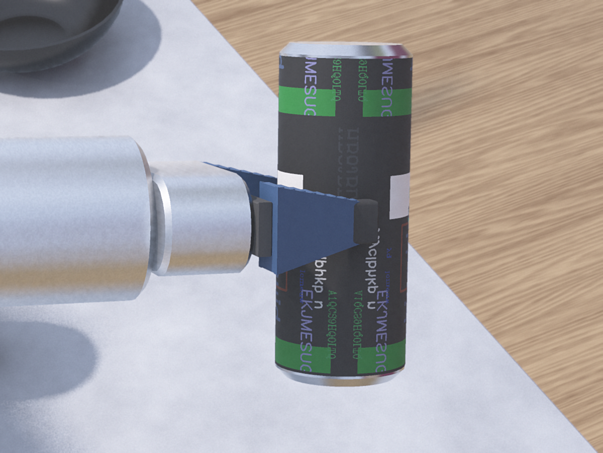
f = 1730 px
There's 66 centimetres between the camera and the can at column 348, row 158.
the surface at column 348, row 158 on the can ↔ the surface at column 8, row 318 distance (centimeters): 47
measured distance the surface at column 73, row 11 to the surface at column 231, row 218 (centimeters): 74
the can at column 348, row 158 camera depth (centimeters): 66
